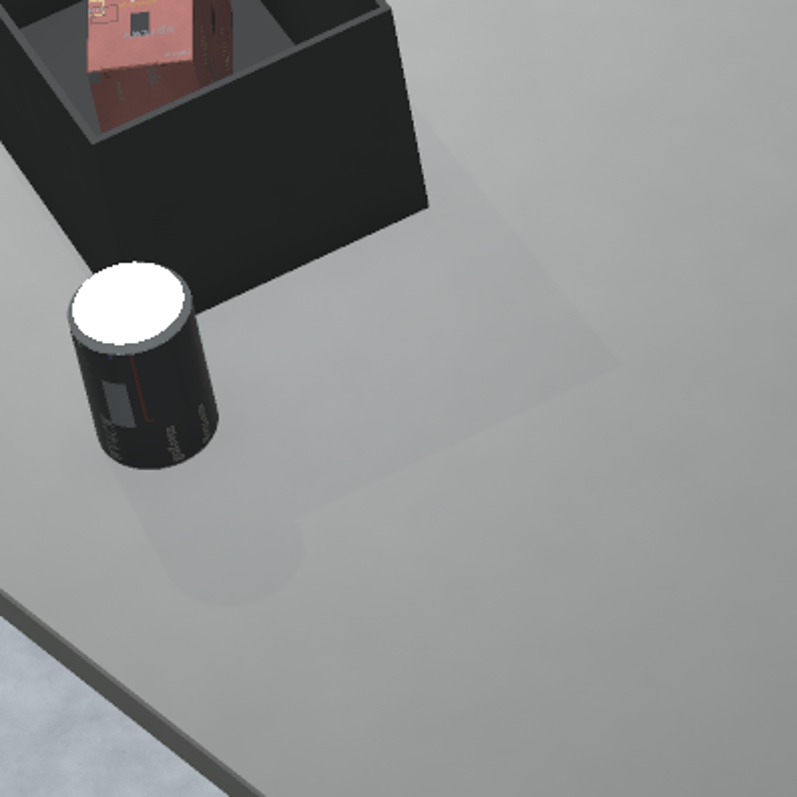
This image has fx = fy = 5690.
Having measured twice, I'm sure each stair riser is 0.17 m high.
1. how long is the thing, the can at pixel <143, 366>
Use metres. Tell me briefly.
0.13 m end to end.
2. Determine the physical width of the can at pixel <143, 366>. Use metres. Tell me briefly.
About 0.07 m across.
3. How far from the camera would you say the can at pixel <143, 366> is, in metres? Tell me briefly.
Depth: 3.33 m.
